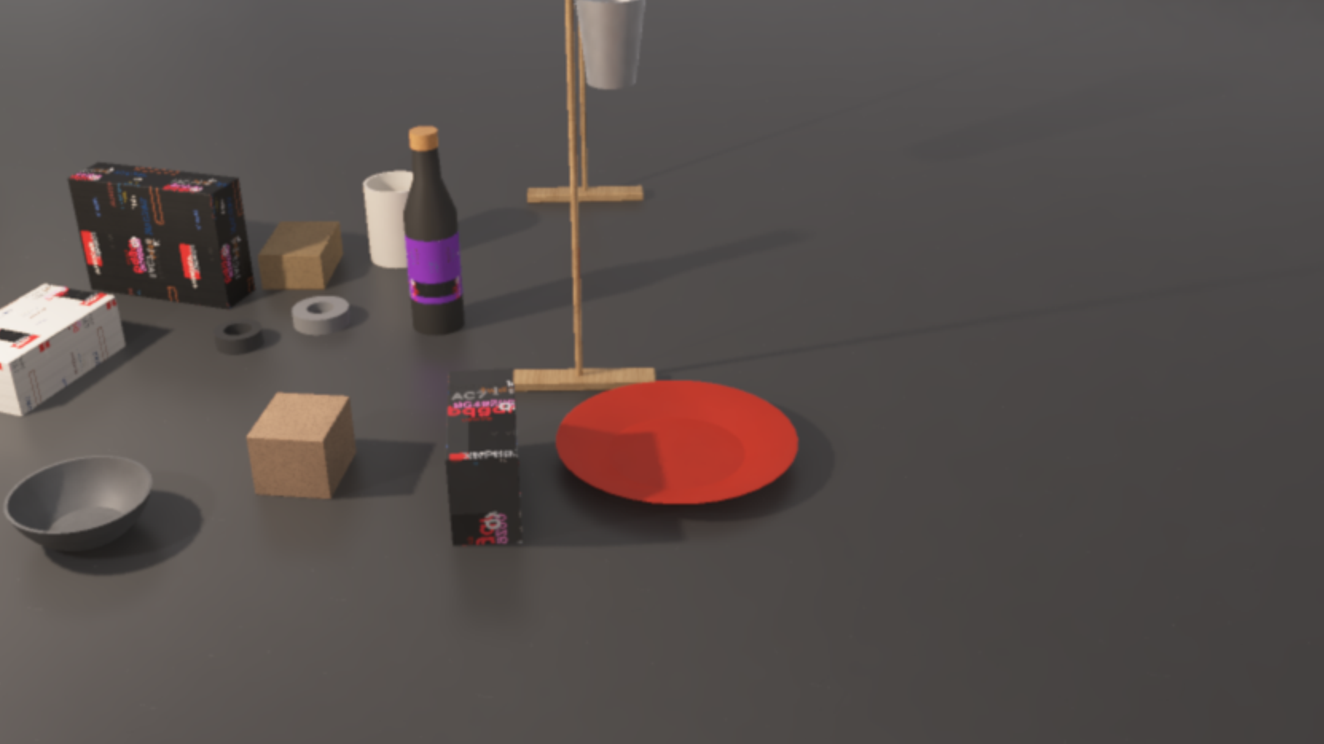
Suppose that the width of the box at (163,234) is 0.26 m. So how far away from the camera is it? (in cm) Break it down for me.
Physical size = 26.0 cm (from the question)
Opposite edges: (78, 226), (247, 245)
Size in the image = √((247 - 78)² + (245 - 226)²) = 170 px
Focal length ≈ 1400 px
Depth = focal length × physical size / size in the image = 1400 × 26.0 / 170 = 214.1 cm
